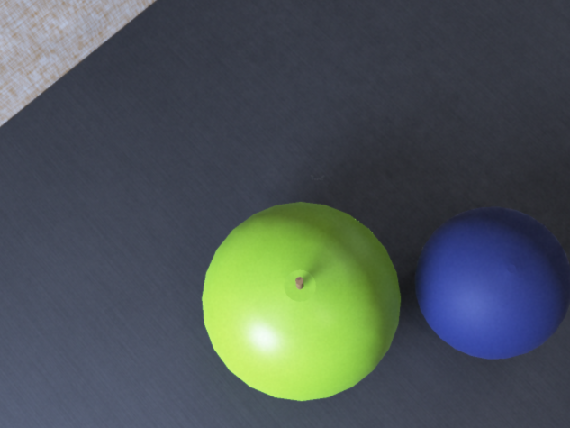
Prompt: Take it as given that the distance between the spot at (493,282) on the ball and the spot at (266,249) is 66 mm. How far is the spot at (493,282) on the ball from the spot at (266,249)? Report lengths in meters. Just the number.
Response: 0.066

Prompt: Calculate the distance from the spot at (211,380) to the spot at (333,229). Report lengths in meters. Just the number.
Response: 0.078

